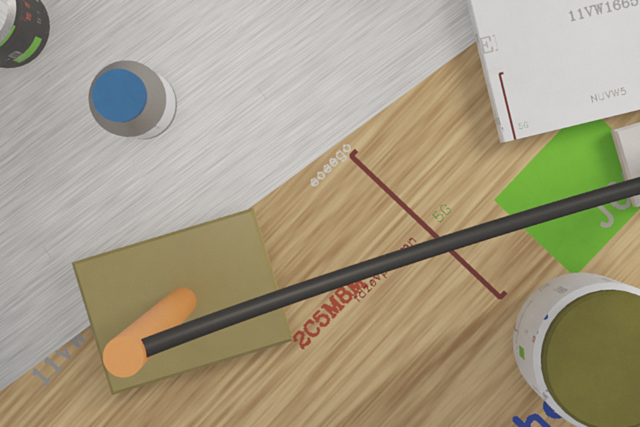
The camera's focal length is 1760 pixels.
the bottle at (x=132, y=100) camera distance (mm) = 992
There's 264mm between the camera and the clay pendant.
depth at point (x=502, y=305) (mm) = 1130
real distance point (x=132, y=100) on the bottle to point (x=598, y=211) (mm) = 322
